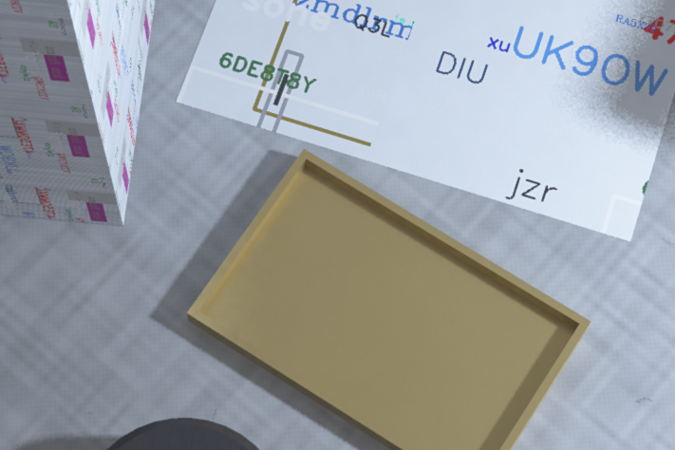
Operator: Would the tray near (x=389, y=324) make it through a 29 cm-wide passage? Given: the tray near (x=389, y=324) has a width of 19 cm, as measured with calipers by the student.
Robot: yes
